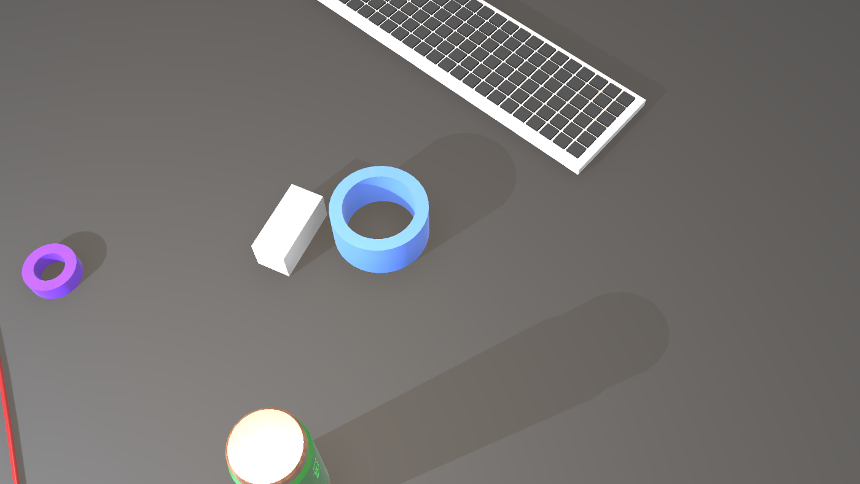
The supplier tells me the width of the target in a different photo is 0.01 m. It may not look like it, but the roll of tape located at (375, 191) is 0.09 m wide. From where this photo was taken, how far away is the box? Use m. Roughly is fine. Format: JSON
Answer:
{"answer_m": 0.77}
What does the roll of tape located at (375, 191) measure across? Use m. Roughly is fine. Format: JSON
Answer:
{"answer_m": 0.09}
